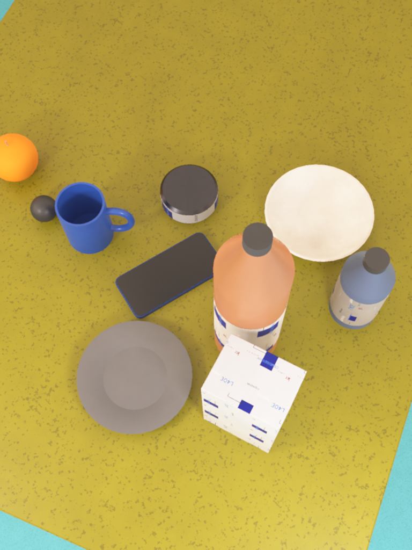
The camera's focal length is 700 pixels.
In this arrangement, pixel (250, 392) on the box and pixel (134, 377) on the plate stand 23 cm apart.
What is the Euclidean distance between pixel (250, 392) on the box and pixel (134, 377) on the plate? 23 cm.
